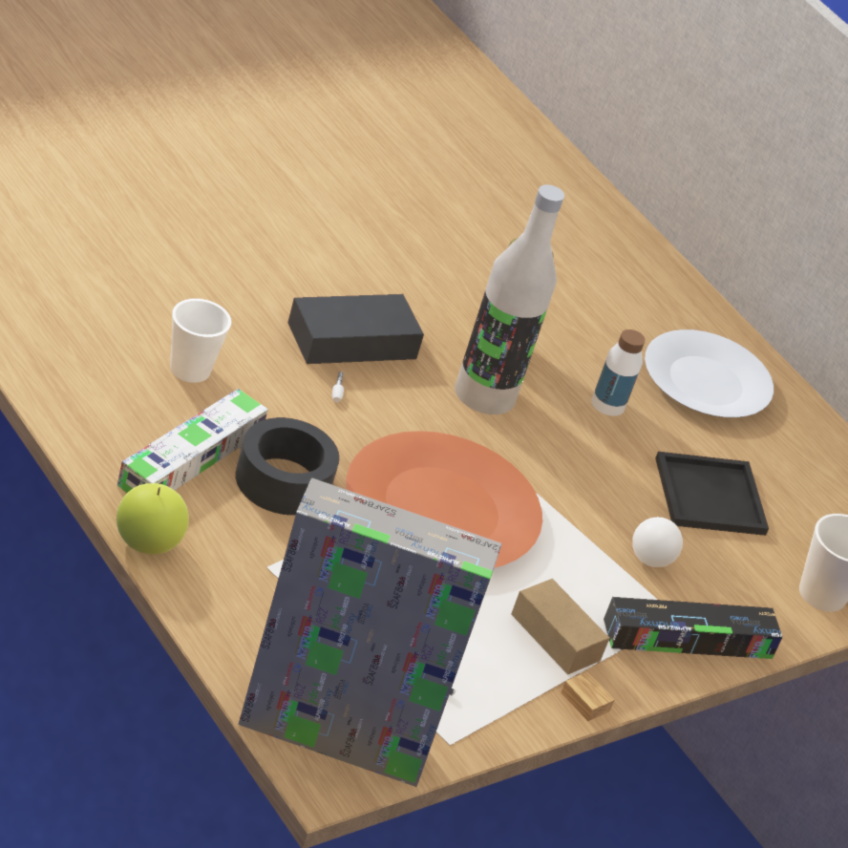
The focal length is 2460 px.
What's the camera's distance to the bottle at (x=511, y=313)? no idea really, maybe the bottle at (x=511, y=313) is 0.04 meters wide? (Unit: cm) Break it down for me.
Physical size ≈ 7.3 cm
Edges: (486, 289), (546, 308)
Apparent size = sqrt((546 - 486)^2 + (308 - 289)^2) = 63 px
Distance from the camera = focal length * physical size / apparent size = 2460 * 7.3 / 63 = 285.0 cm
